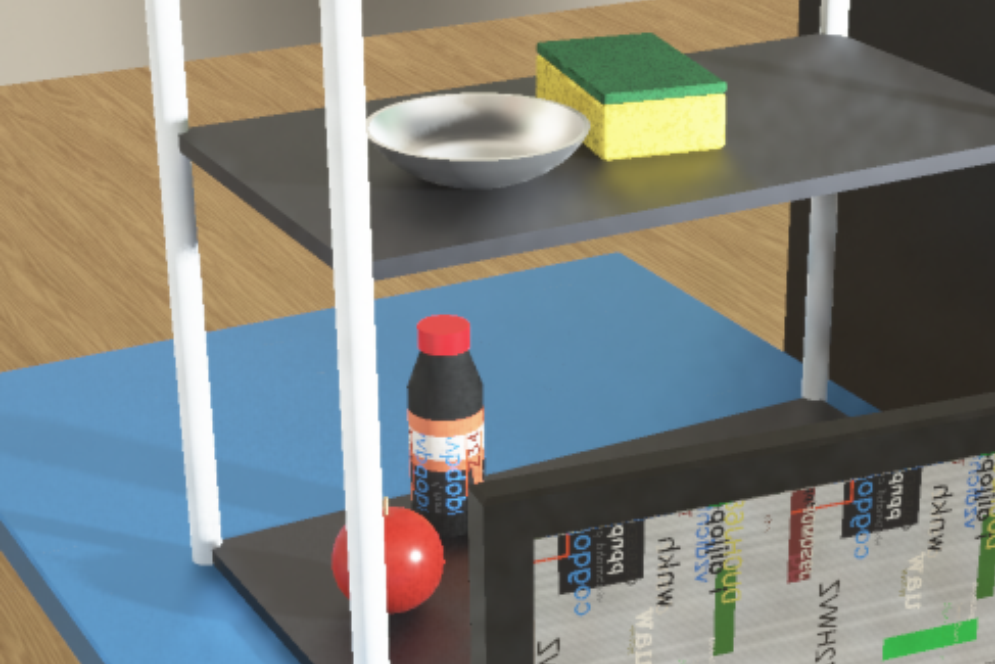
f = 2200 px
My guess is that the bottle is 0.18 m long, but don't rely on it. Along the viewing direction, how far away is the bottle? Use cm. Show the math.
Actual span: about 13.2 cm
Edge pixels: (445, 315), (445, 536)
Span in pixels = 536 - 315 = 221 px
Depth = focal length * actual span / span in pixels = 2200 * 13.2 / 221 = 131.4 cm
